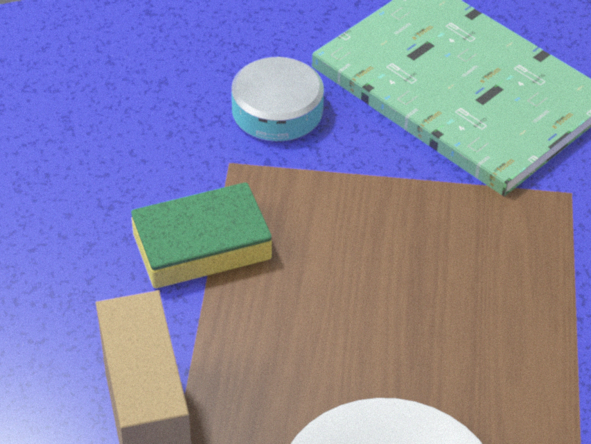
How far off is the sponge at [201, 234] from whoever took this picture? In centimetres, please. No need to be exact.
119

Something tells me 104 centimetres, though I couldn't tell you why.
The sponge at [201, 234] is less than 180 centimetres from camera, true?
Yep.

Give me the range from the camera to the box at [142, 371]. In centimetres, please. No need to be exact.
102

